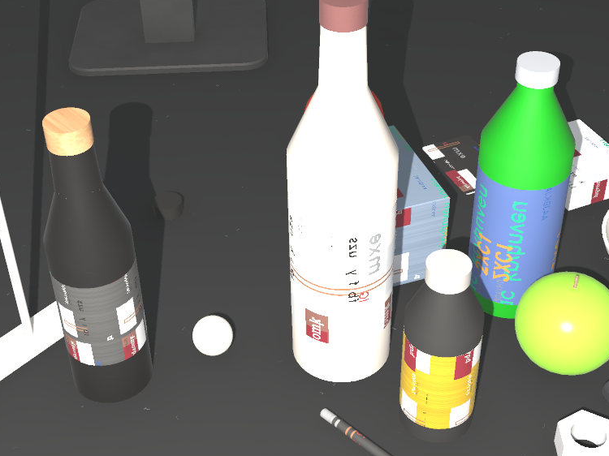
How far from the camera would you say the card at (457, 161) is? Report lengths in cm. ~102.8 centimetres
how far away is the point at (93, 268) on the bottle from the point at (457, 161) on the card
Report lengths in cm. ~43.7 centimetres
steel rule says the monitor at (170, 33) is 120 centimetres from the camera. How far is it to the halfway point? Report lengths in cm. 60 centimetres
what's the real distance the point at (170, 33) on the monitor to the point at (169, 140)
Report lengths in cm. ~18.6 centimetres
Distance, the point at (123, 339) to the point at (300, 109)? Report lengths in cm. ~42.1 centimetres
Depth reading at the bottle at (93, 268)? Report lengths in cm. ~71.5 centimetres
